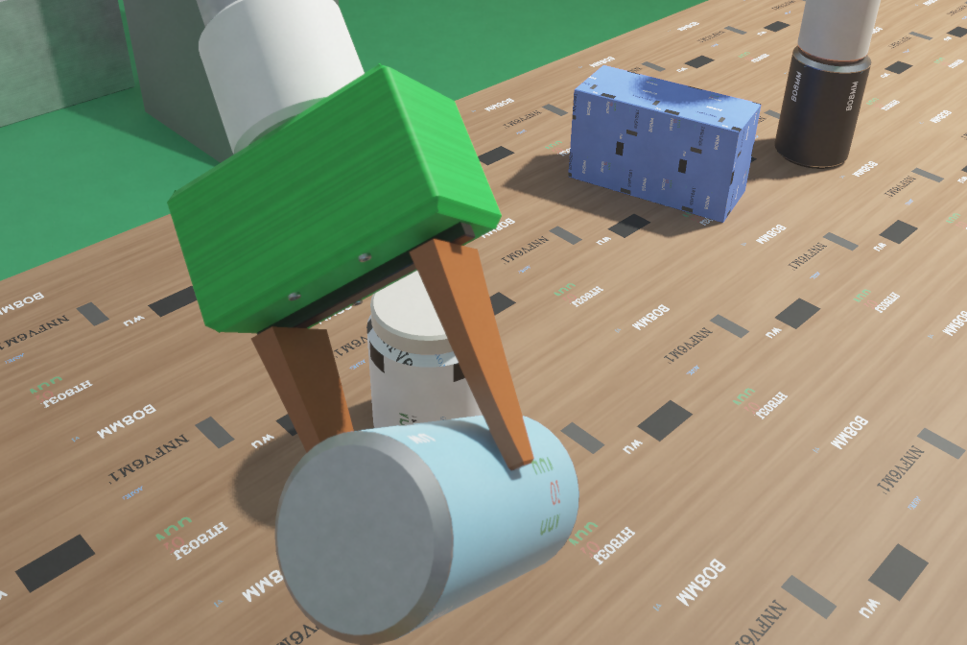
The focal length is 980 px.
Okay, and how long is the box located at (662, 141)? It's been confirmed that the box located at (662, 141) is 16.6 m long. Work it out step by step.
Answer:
16.6 m can't be right, so I'll go by the picture.
Depth ≈ 89.7 cm
Edge pixels: (572, 121), (749, 165)
Size in pixels = √((749 - 572)² + (165 - 121)²) = 182 px
Real size = depth · size in pixels / focal length = 89.7 · 182 / 980 = 16.7 cm
